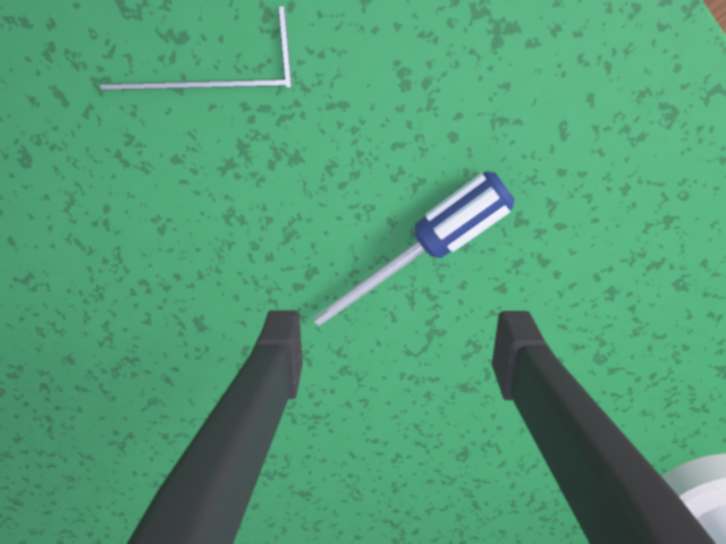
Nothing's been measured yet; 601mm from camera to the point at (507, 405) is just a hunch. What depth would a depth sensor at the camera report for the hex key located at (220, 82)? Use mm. 222mm
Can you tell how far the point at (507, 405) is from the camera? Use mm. 304mm
